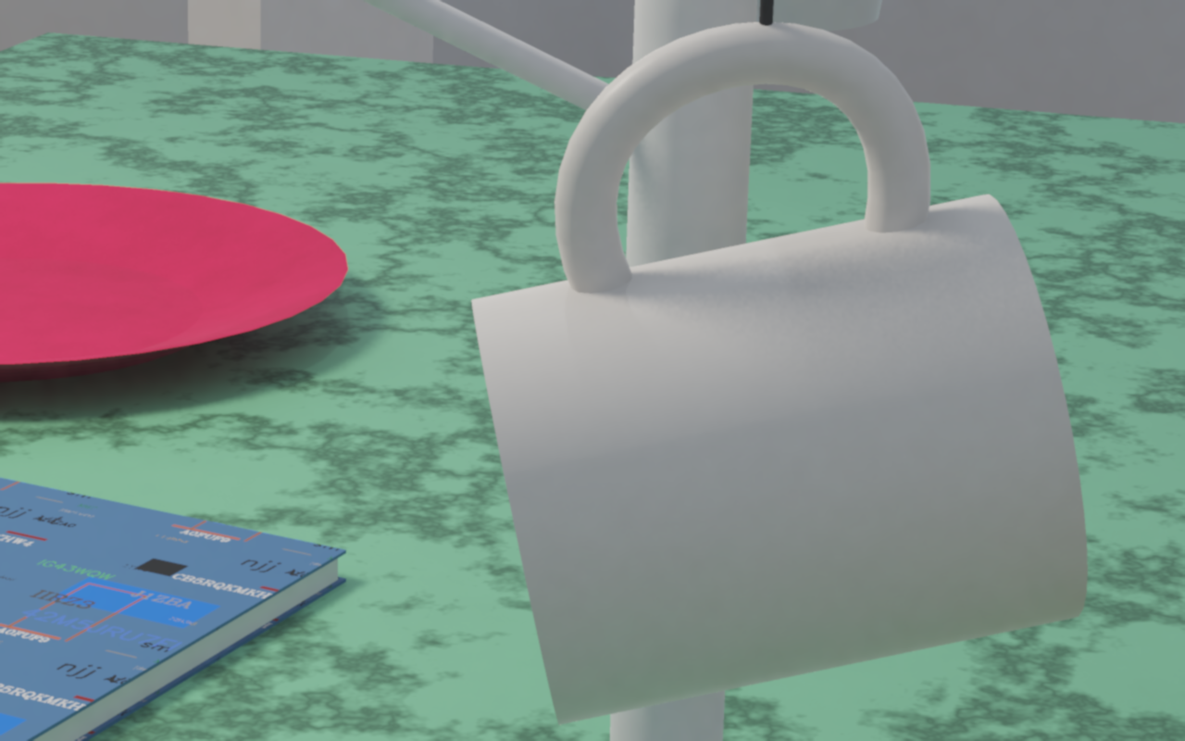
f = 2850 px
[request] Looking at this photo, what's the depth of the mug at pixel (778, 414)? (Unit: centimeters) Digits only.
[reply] 43.3
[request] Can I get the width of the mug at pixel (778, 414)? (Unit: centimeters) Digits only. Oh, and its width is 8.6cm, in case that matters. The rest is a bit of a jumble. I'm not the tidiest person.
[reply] 8.6
